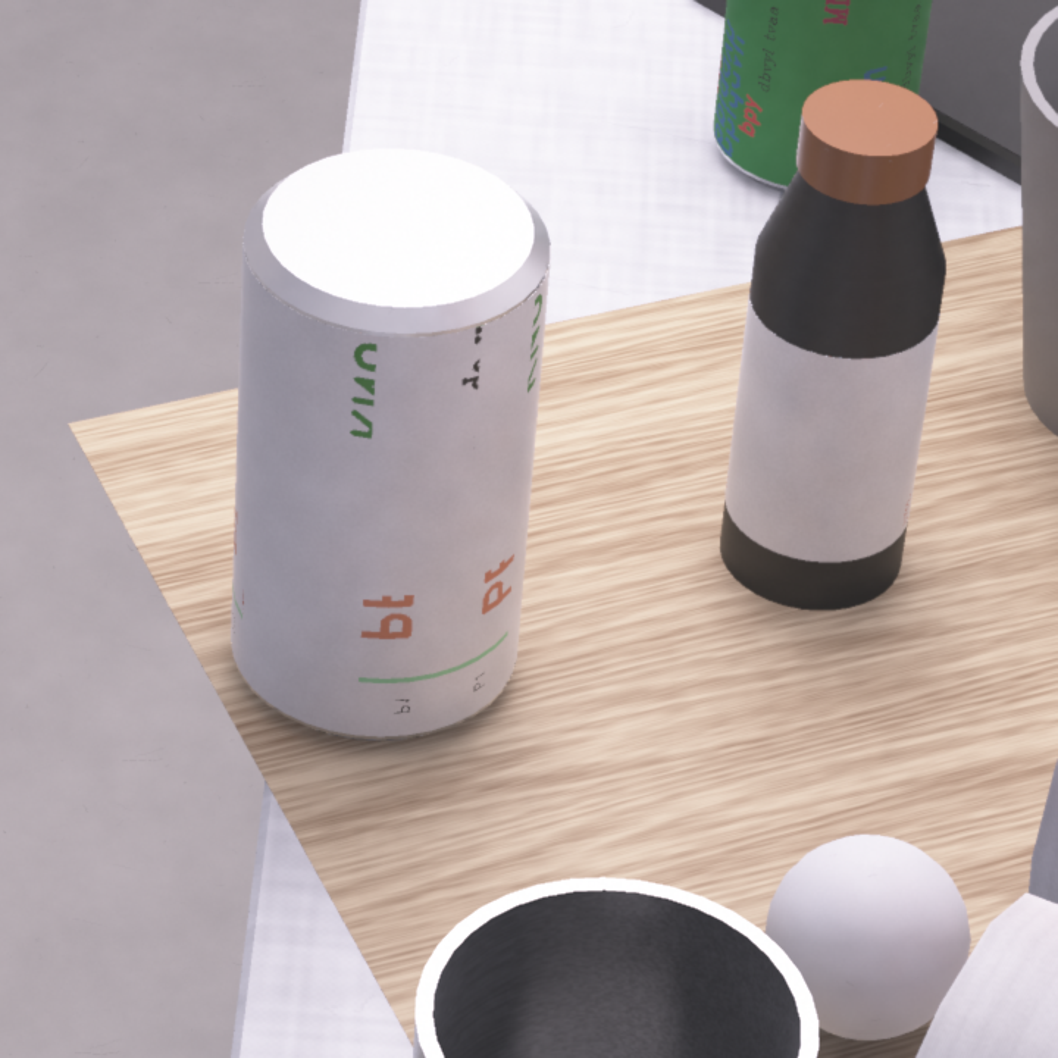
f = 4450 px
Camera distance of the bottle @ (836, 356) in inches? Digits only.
39.4
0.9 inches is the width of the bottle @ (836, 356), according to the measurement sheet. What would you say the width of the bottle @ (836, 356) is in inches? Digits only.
0.9
